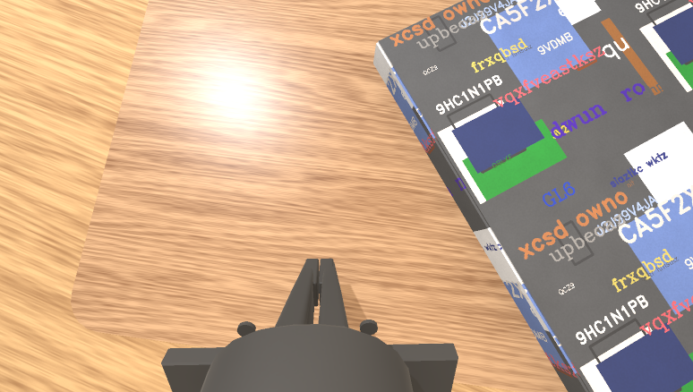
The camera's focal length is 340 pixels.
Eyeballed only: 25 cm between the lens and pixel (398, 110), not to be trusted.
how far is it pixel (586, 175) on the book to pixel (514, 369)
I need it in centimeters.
9 cm
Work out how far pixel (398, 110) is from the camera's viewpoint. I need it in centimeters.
18 cm
